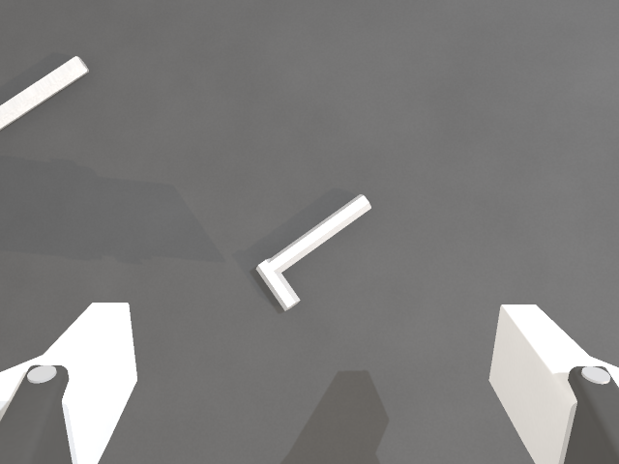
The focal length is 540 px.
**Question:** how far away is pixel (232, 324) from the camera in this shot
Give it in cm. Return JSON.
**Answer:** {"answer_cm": 18.8}

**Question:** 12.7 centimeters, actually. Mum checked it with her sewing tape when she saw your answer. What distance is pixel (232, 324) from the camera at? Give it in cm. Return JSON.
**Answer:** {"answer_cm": 12.7}

